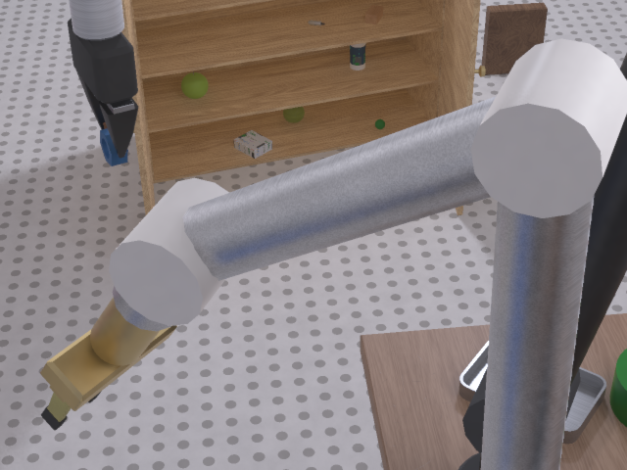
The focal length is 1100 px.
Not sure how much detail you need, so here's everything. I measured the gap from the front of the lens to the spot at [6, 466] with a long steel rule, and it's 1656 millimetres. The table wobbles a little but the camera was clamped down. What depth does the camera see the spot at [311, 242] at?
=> It's 537 millimetres away.
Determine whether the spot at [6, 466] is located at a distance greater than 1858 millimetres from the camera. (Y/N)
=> N
